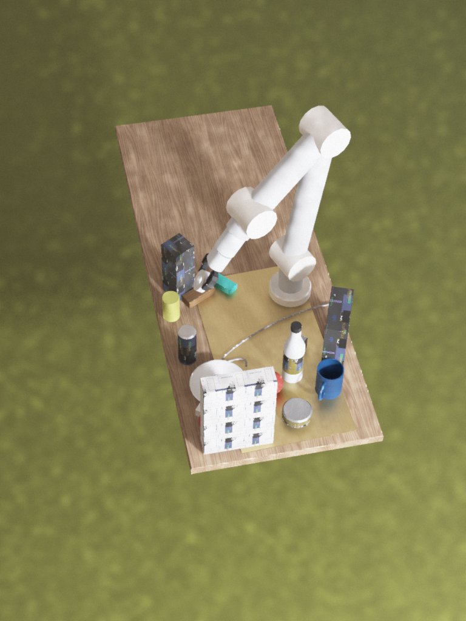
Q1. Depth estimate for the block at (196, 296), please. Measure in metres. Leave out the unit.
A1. 3.84

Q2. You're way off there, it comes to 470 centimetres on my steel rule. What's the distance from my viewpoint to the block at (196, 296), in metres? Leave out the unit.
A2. 4.7

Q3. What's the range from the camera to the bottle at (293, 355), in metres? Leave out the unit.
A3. 4.38

